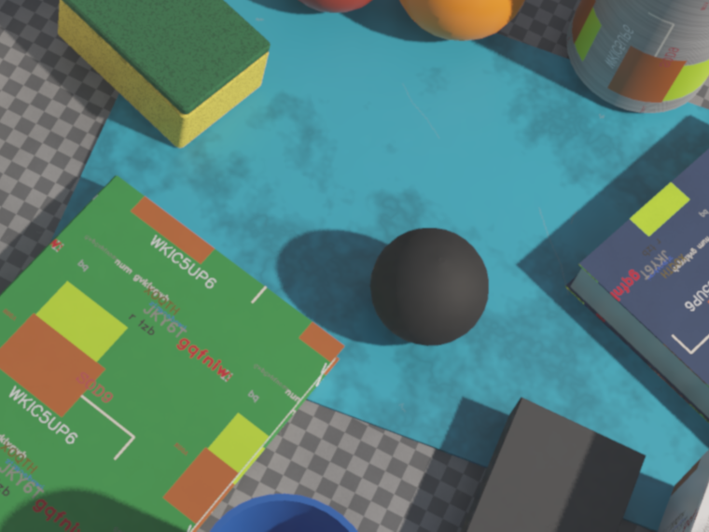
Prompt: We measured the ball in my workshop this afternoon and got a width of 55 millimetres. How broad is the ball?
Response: 55 millimetres

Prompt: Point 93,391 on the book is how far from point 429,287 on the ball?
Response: about 163 millimetres

